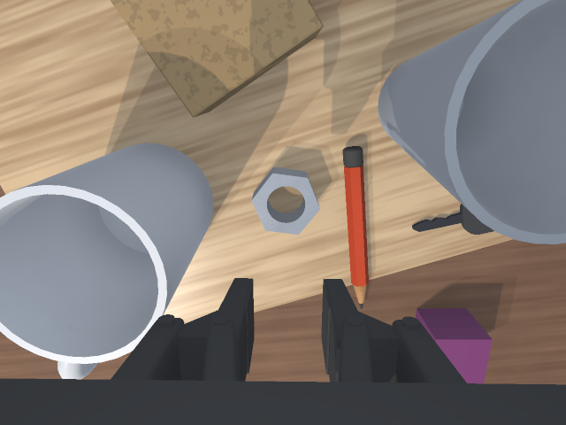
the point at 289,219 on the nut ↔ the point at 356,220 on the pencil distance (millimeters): 38
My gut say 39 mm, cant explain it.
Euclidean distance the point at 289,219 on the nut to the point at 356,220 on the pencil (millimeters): 38
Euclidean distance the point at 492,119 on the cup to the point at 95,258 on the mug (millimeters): 206
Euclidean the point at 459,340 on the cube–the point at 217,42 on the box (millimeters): 197
